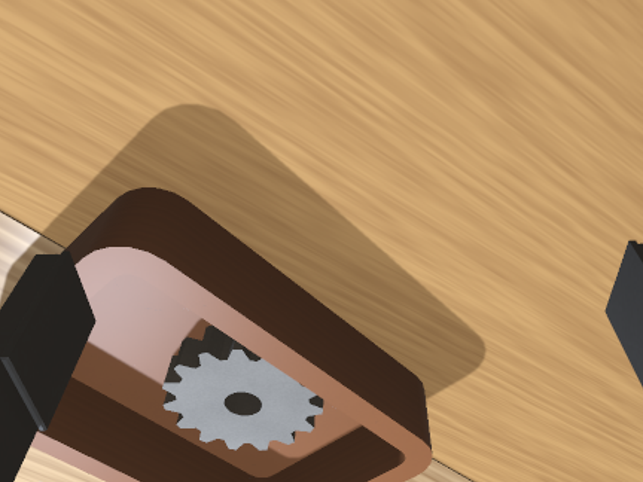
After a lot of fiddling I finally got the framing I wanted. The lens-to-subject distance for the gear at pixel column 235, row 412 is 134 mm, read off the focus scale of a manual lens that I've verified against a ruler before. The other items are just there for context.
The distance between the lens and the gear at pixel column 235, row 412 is 134 mm.
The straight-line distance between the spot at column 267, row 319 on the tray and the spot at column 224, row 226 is 20 mm.
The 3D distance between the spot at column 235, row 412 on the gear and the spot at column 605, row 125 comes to 95 mm.
